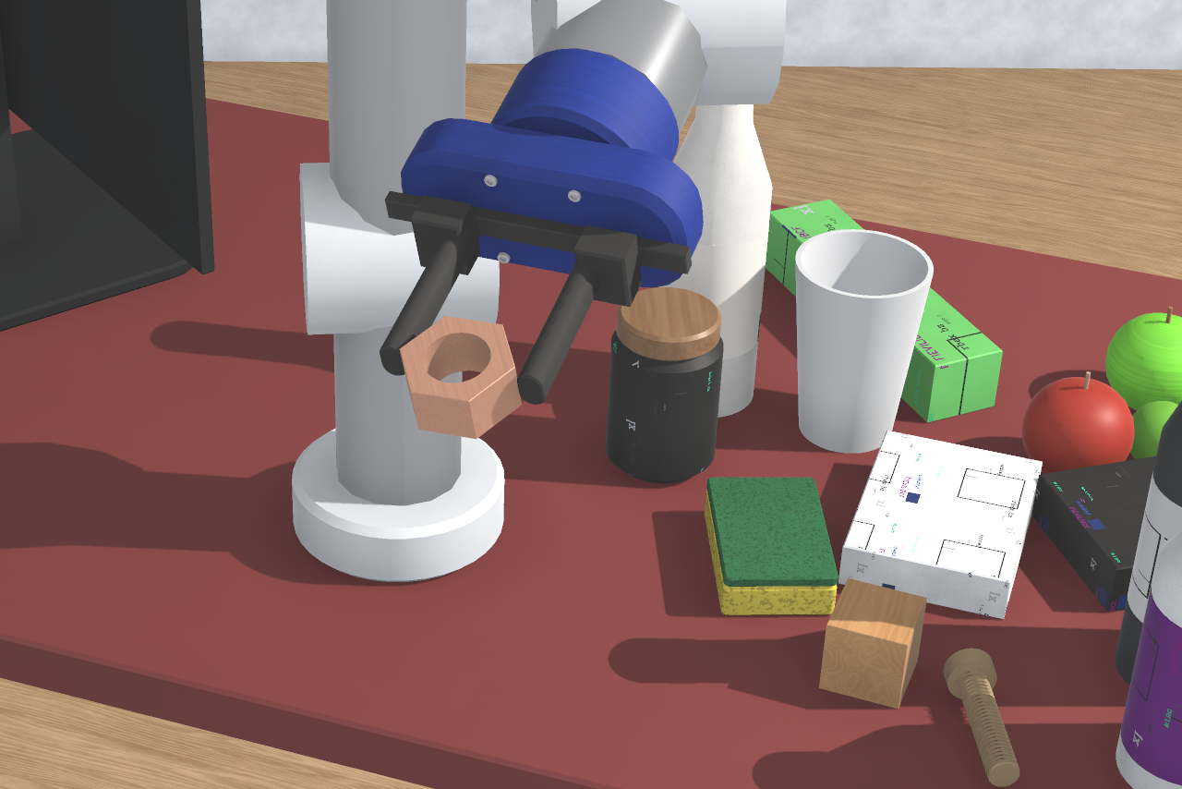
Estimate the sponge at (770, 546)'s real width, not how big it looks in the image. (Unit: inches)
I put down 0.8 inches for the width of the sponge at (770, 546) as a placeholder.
2.5 inches.

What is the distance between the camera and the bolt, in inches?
45 inches.

